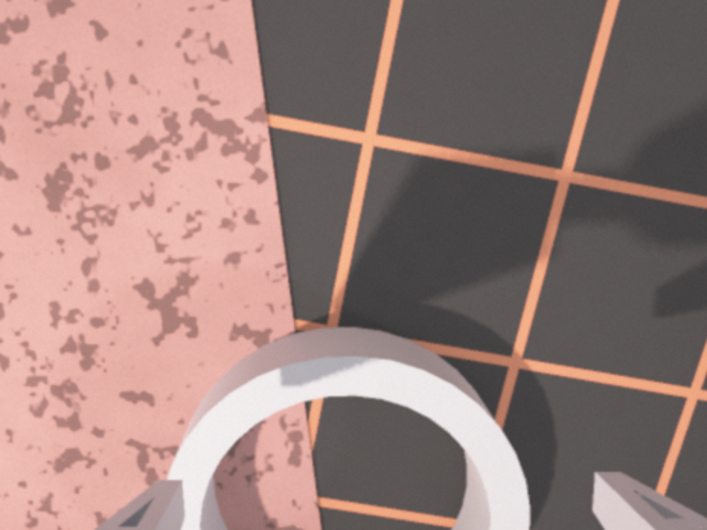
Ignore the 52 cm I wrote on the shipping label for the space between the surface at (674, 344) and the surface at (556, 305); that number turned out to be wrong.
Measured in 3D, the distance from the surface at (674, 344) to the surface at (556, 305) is 4 cm.
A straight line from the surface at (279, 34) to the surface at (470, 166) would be 6 cm long.
